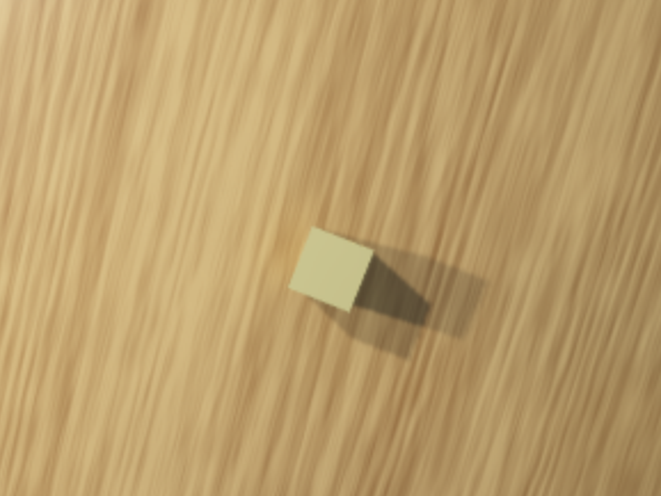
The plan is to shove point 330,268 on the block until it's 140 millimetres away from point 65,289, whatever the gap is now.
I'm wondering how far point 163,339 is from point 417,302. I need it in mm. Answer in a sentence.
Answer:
Between point 417,302 and point 163,339, the distance is 103 millimetres.
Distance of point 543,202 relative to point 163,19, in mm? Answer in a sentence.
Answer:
The segment joining point 163,19 and point 543,202 has a length of 165 millimetres.
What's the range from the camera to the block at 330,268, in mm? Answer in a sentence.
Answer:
The range from the camera to the block at 330,268 is 212 millimetres.
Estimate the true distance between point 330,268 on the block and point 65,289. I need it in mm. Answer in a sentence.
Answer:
The distance from point 330,268 on the block to point 65,289 is 110 millimetres.
